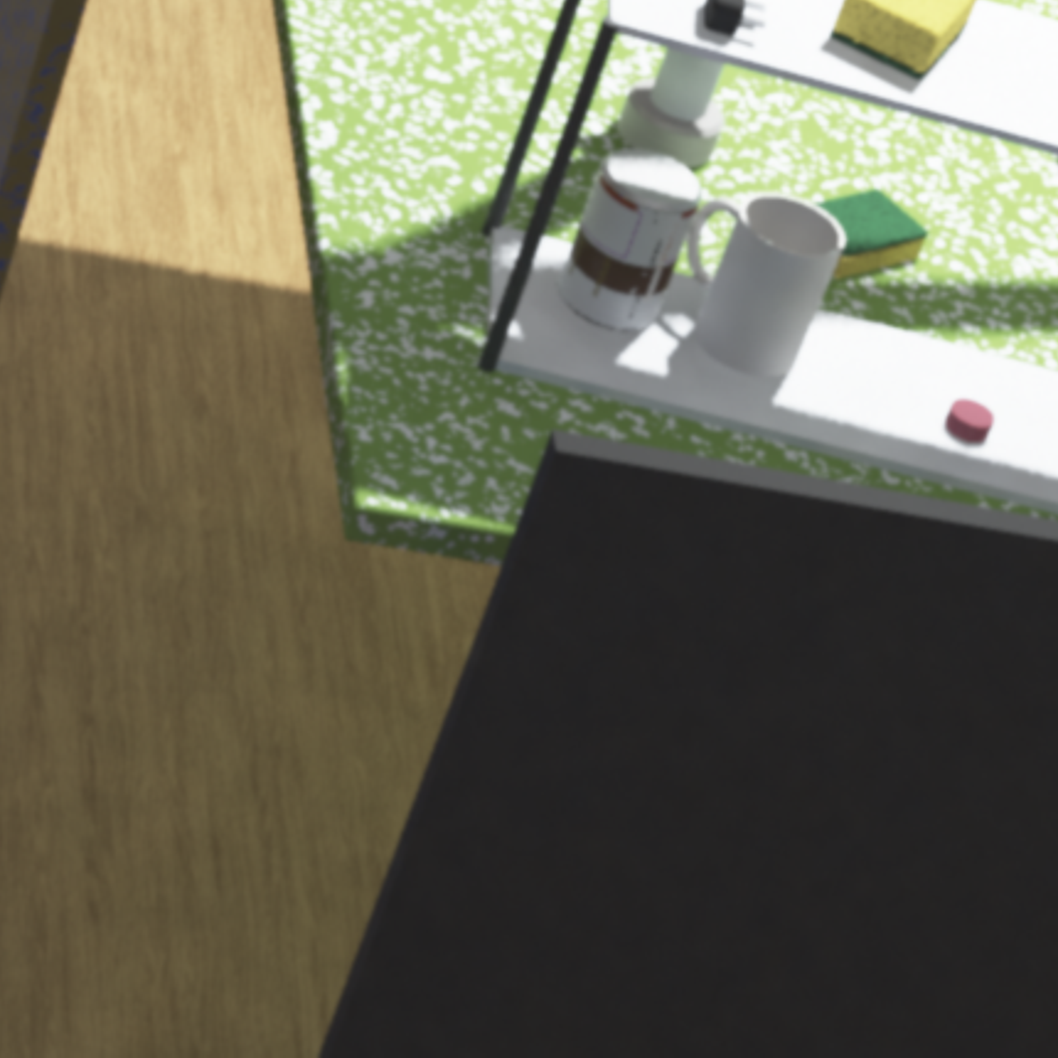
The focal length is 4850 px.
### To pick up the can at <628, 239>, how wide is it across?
Probably around 0.07 metres.

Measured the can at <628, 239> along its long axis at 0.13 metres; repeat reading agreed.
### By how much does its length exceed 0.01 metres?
That comes to 0.12 metres.

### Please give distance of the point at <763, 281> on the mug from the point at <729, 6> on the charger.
Straight line: 0.26 metres.

